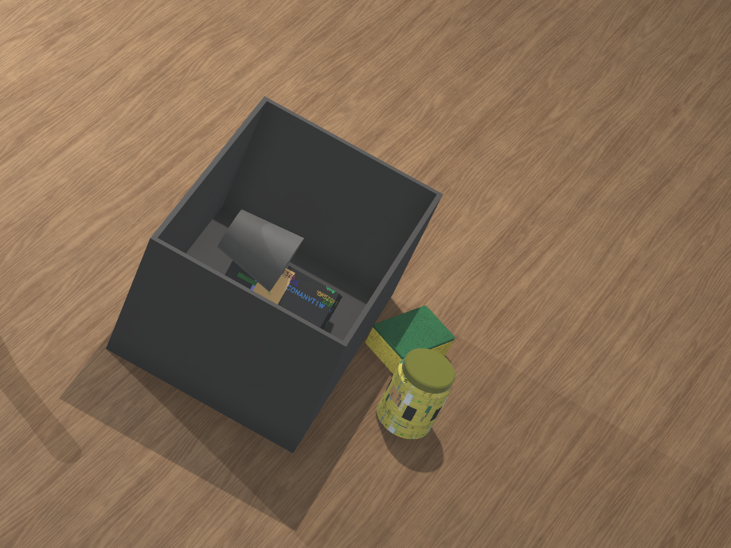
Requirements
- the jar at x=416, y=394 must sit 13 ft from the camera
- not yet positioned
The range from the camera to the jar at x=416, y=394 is 10.8 ft.
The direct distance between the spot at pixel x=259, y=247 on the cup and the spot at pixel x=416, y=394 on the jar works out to 1 ft.
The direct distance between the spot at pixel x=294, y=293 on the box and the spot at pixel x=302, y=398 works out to 0.7 ft.
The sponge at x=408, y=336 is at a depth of 11.3 ft.
